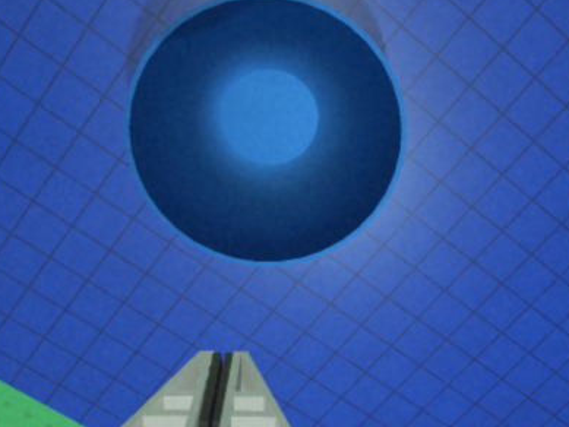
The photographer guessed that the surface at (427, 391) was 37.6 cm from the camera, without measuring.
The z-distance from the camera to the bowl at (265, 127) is 37.4 cm.
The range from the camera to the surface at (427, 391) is 45.8 cm.
